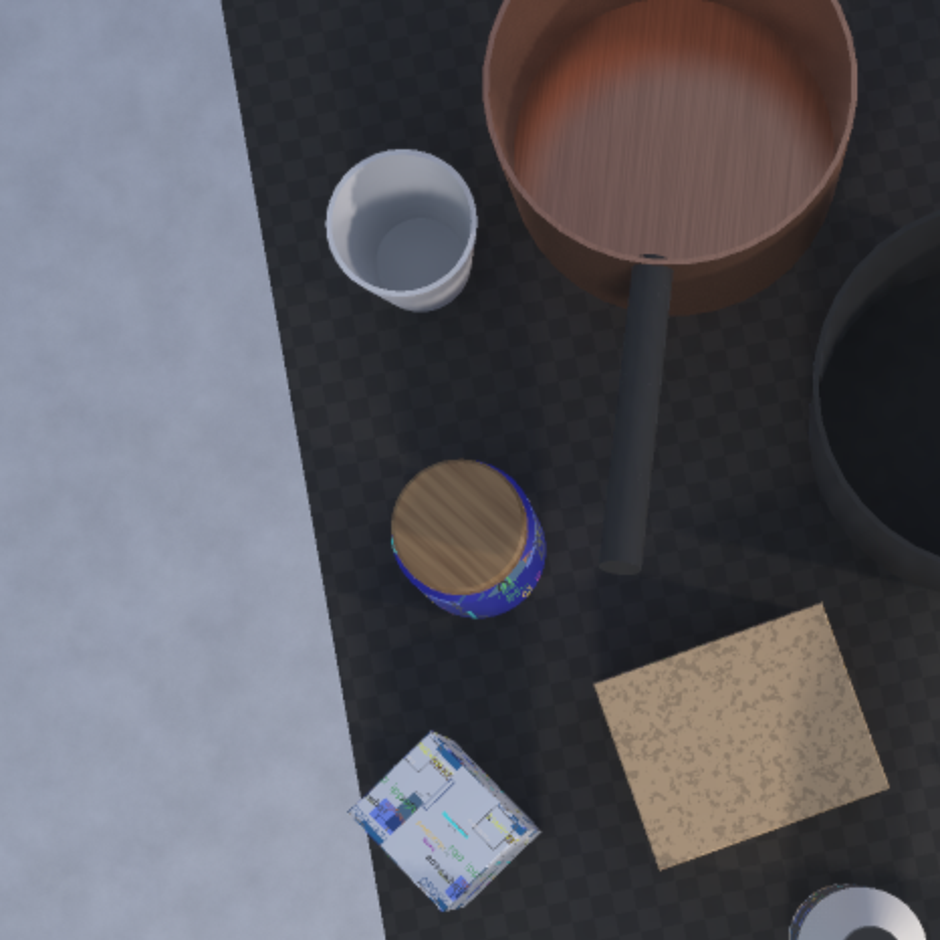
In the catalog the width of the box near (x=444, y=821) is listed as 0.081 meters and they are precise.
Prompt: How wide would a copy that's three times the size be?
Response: 0.243 meters

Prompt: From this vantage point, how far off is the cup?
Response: about 1.268 meters

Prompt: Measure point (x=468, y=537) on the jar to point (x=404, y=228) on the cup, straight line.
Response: about 0.235 meters

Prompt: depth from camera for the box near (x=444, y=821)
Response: about 1.134 meters

